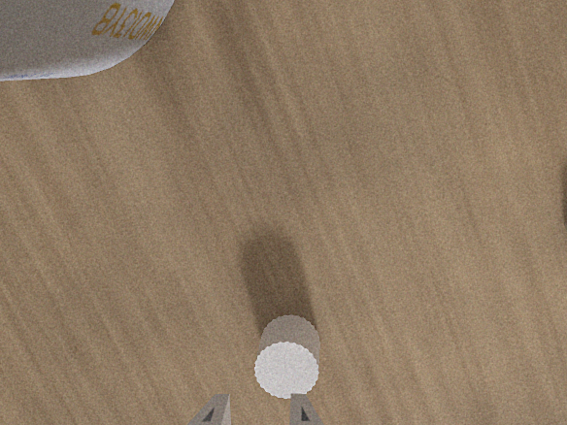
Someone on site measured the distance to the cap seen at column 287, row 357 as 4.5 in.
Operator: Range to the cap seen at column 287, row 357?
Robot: It's 4.5 in, as stated.
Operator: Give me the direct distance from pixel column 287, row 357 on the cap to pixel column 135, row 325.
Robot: It comes to 1.6 in.
